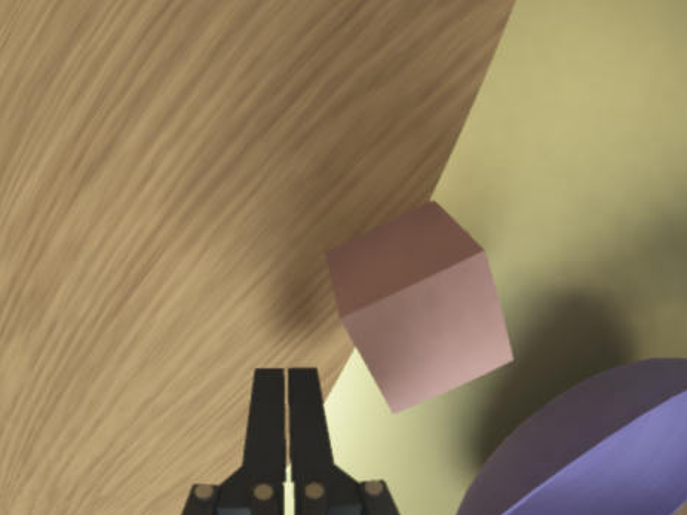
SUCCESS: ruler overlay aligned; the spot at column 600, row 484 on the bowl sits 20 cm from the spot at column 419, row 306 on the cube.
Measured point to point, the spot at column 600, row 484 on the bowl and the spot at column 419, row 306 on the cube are 20 cm apart.
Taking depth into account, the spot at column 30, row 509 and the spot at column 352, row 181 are 25 cm apart.
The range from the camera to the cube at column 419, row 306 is 9 cm.
